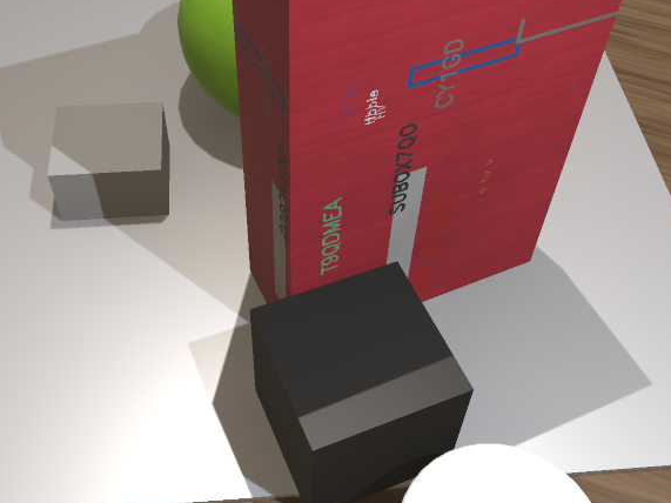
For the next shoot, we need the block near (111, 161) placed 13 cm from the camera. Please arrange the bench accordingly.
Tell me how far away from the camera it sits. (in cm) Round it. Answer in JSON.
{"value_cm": 28}
